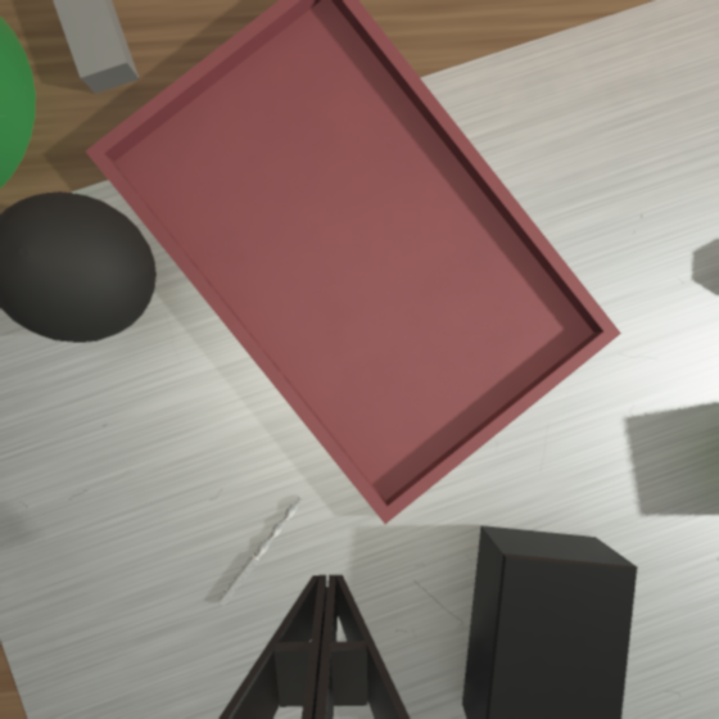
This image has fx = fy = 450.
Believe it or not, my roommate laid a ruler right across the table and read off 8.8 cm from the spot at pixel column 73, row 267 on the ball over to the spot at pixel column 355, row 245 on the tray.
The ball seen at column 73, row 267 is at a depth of 12.3 cm.
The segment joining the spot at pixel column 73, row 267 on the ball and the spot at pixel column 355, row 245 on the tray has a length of 8.8 cm.
